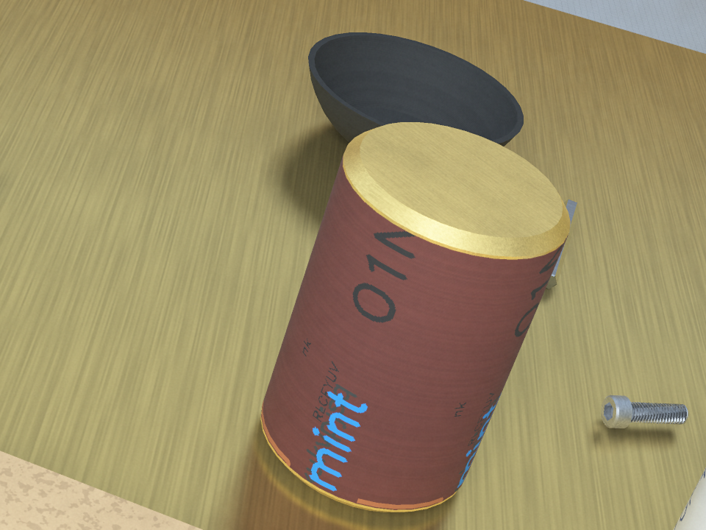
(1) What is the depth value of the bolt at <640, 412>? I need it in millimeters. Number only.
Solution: 598
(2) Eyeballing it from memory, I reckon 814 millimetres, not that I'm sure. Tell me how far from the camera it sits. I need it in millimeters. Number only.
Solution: 598
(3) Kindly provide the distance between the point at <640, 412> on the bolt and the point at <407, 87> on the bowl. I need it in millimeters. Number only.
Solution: 239
